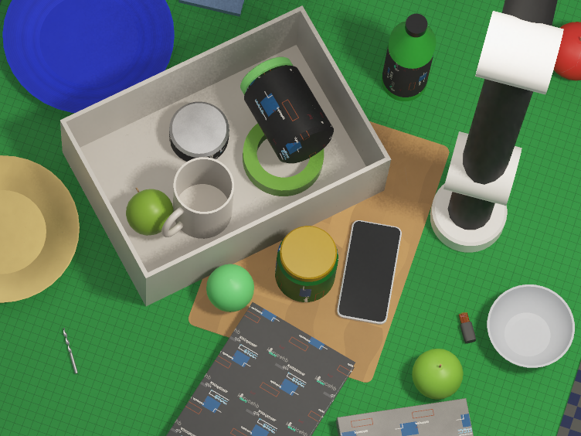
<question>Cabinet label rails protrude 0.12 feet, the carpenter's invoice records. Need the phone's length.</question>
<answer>The true length of the phone, not its pixel size, is 0.5 feet.</answer>
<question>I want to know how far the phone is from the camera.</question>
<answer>The range from the camera to the phone is 13.1 feet.</answer>
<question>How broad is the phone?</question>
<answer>The true width of the phone is 0.2 feet.</answer>
